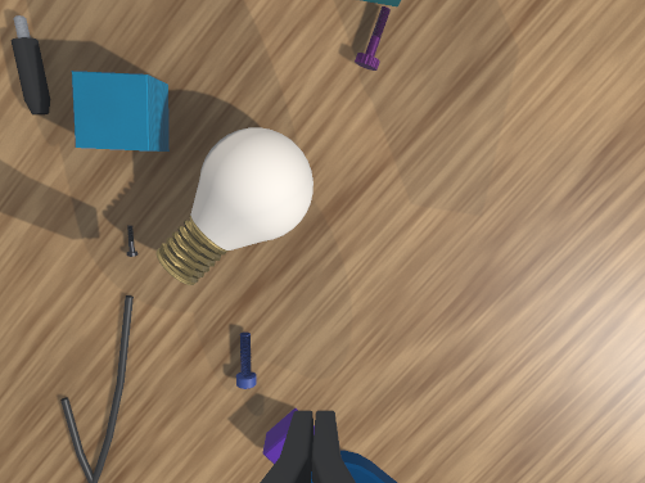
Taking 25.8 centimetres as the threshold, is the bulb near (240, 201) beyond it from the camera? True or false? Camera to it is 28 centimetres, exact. true
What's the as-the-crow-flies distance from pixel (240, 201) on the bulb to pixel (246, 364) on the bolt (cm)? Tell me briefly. I get 13.2 centimetres.
